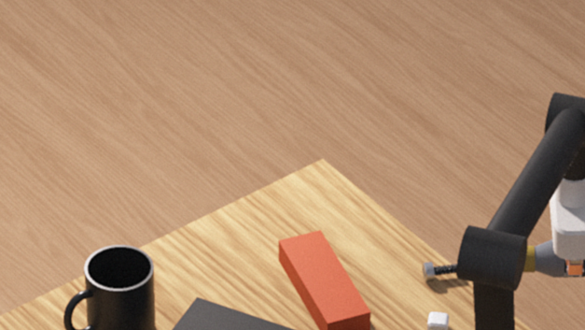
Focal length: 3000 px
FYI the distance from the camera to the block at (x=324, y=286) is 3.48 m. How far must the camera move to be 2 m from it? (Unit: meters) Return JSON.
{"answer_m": 1.48}
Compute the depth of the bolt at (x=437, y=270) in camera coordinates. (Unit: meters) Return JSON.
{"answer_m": 3.53}
